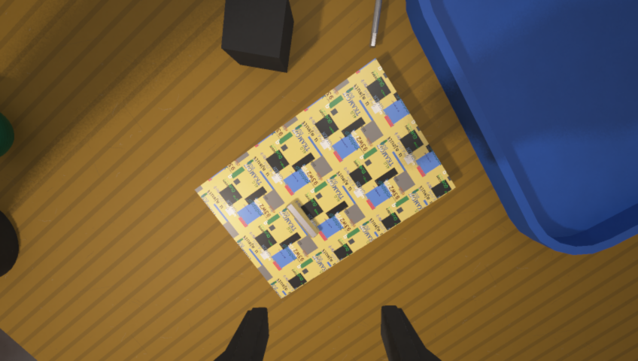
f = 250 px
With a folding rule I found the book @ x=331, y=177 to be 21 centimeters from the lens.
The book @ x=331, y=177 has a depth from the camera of 21 centimeters.
